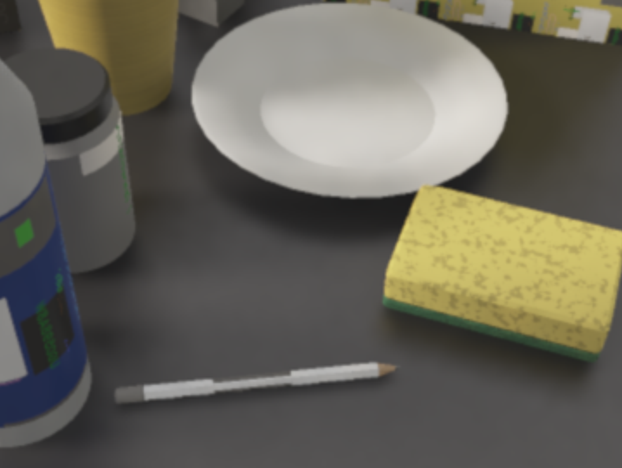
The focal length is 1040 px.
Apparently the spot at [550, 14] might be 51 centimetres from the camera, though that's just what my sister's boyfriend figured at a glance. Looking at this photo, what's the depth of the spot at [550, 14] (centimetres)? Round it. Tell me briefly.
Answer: Close to 68 centimetres.
